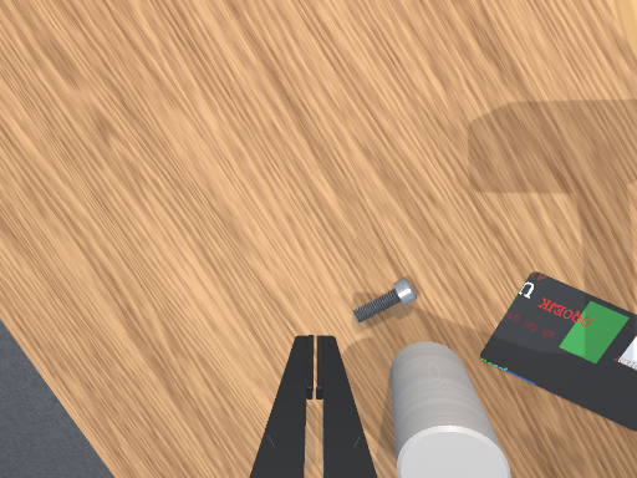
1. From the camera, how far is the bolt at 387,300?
Approximately 6.6in.
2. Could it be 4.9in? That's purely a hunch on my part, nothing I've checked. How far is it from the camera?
Approximately 6.6in.
